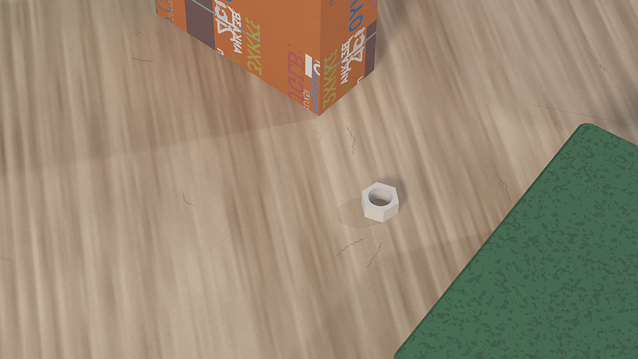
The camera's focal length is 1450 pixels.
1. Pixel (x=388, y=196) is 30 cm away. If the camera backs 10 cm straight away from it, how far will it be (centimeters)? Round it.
40 cm
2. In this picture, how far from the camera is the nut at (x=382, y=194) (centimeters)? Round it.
30 cm
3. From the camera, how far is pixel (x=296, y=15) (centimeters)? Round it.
30 cm
